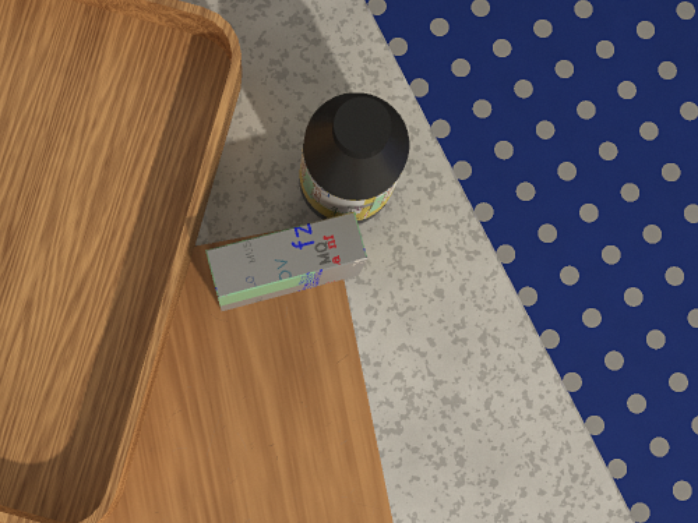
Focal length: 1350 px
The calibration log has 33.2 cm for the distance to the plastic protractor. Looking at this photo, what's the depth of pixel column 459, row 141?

151.8 cm

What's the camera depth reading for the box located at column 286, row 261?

75.4 cm

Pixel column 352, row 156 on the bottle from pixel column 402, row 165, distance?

4.1 cm

